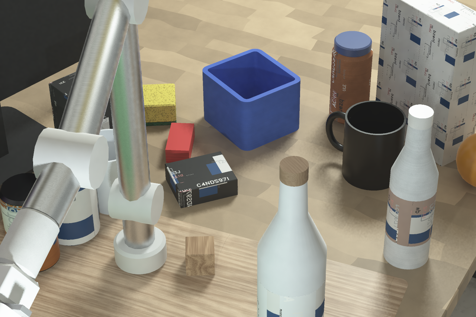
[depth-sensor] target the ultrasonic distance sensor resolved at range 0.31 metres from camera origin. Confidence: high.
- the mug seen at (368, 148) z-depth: 1.52 metres
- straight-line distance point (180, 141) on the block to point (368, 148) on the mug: 0.29 metres
